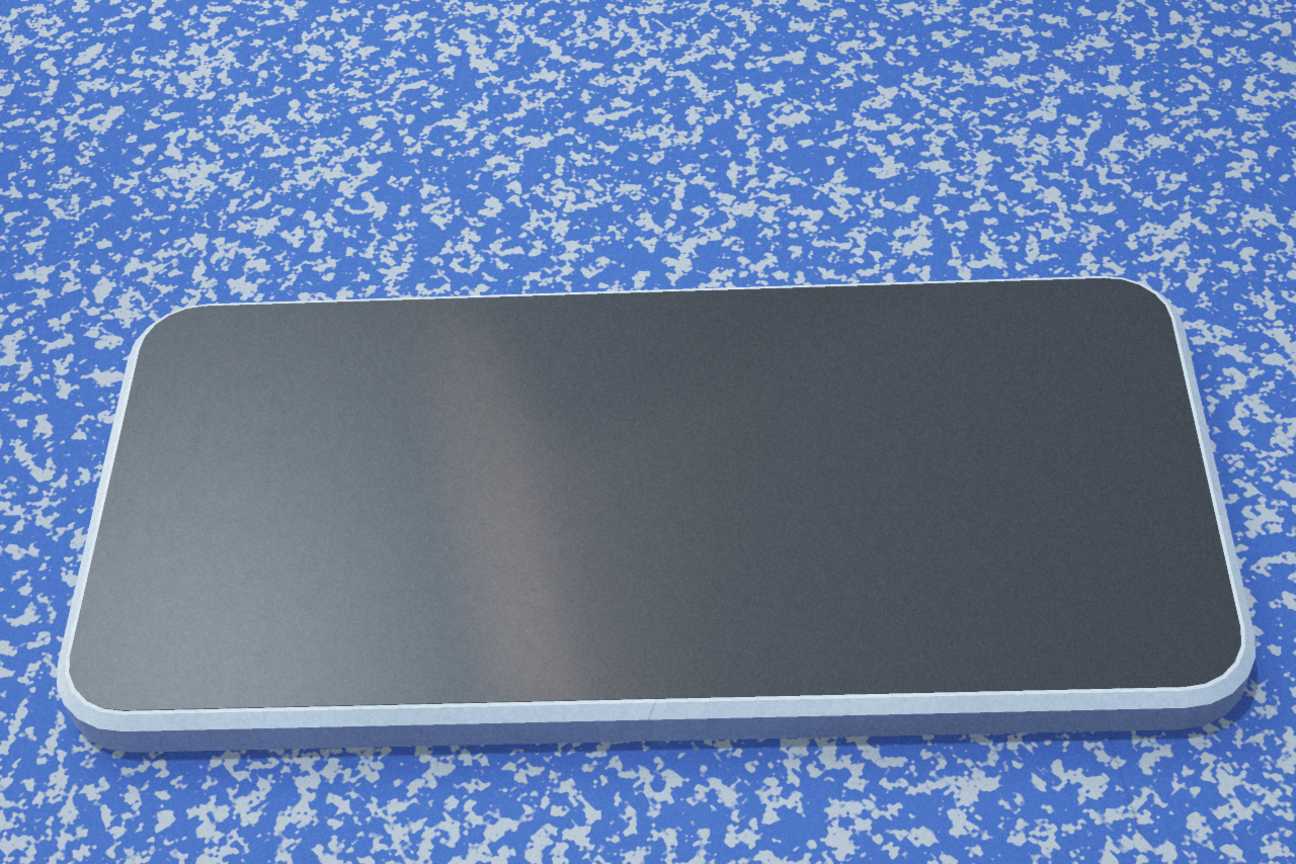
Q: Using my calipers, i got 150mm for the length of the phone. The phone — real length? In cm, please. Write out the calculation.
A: Physical size = 15.0 cm (your figure)
Answer: 15.0 cm
